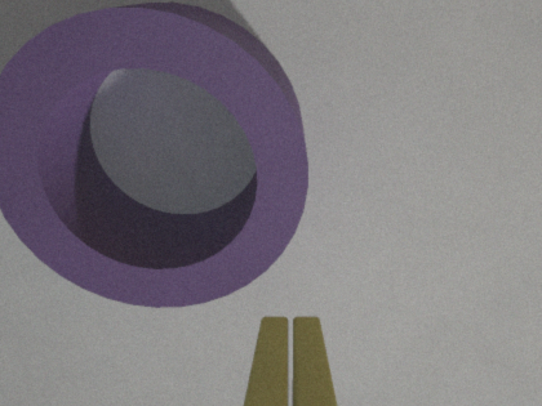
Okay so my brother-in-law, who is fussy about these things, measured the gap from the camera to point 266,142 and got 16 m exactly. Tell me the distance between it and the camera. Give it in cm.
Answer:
I think there's been a mix-up: it looks like 16 cm, not 16 m.
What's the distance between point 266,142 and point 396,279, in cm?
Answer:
~12 cm
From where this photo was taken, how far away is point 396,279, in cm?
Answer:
~24 cm
